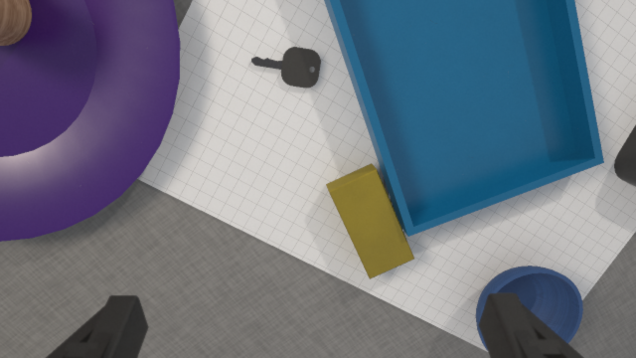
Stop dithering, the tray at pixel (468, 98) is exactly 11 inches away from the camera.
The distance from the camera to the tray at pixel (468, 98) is 11 inches.
